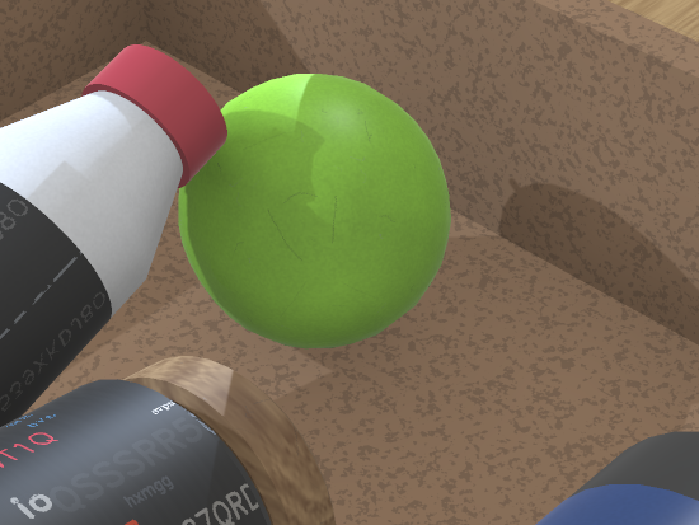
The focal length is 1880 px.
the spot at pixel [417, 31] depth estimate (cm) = 46
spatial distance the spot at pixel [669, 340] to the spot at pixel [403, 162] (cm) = 9
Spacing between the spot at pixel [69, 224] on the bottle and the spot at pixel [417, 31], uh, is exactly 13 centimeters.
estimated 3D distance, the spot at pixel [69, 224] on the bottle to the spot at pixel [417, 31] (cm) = 13
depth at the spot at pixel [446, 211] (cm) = 44
